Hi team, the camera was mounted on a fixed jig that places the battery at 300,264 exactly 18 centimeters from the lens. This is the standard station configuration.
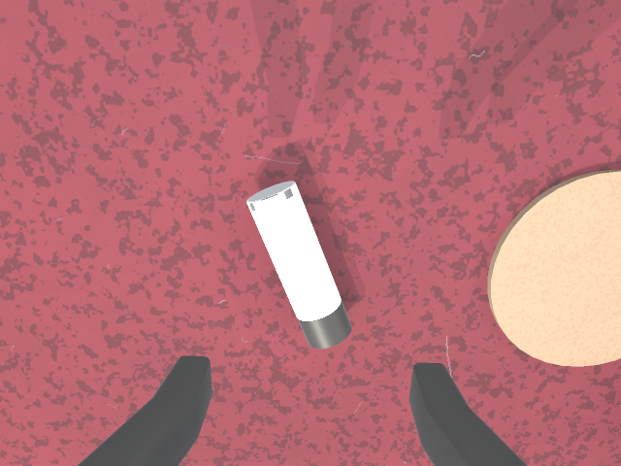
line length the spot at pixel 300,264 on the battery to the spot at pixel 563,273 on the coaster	12 centimeters
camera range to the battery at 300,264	18 centimeters
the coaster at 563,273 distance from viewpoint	20 centimeters
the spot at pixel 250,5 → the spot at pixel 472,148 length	11 centimeters
